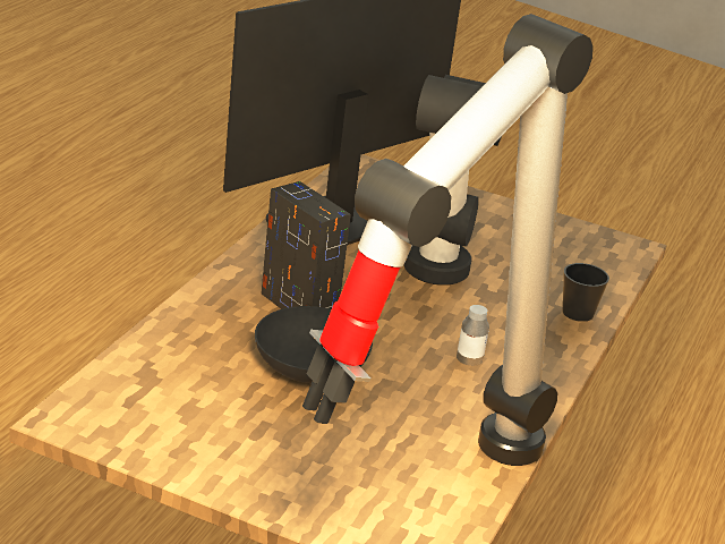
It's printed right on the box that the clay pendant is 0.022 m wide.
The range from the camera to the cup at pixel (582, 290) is 2.5 m.
